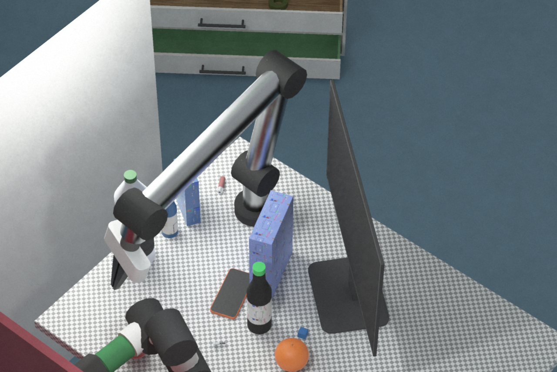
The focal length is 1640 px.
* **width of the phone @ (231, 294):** 0.07 m
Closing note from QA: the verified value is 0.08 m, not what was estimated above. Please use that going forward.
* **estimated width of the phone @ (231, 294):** 0.08 m
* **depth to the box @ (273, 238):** 4.47 m
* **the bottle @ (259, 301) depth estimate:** 4.46 m
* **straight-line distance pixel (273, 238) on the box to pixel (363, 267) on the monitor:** 0.3 m
